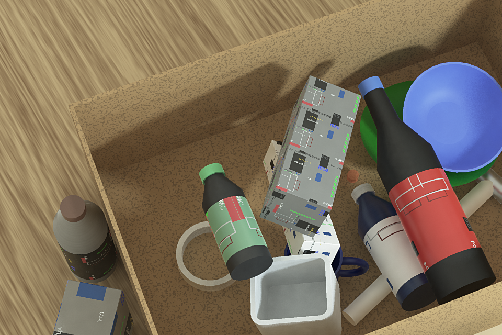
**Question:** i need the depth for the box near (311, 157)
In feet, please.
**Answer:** 4.4 feet from the camera.

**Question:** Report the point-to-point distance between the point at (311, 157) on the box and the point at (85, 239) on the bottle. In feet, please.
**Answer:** About 1 foot, straight-line.

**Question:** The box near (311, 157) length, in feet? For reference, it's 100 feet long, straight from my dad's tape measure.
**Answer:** About 0.6 feet, going by the photo. Is 100 feet a typo?

